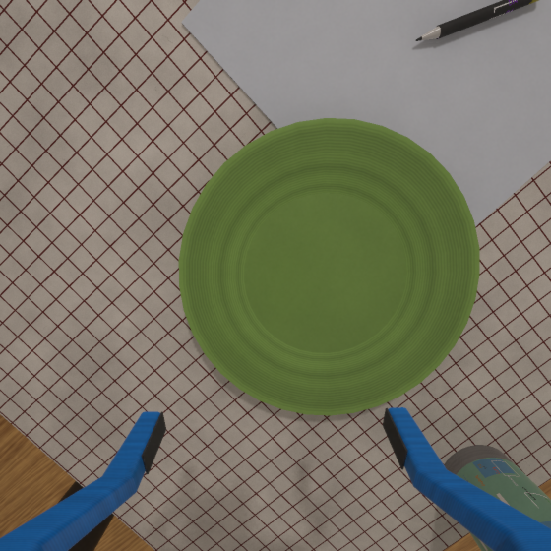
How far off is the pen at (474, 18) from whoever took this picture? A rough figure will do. The scene depth at the pen at (474, 18) is 20 cm.
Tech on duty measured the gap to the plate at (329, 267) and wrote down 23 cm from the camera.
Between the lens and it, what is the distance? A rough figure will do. The distance from the camera to the plate at (329, 267) is 23 cm.
